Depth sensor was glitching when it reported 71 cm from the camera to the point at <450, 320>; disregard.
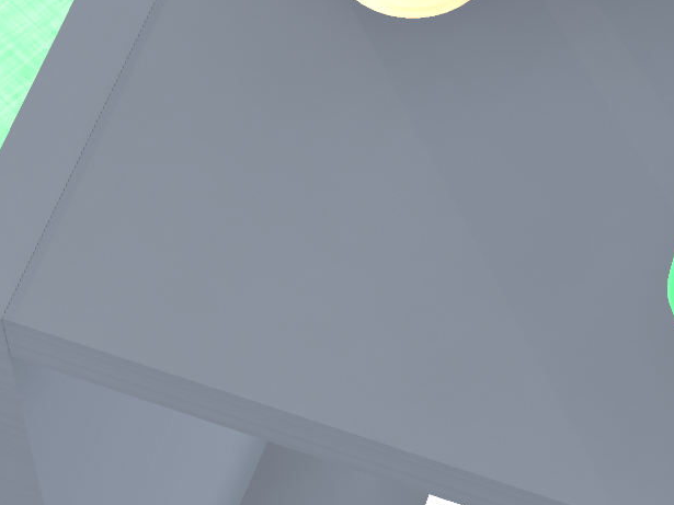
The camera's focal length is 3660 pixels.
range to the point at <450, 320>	81 cm
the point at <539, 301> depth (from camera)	81 cm
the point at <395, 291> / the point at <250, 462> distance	30 cm
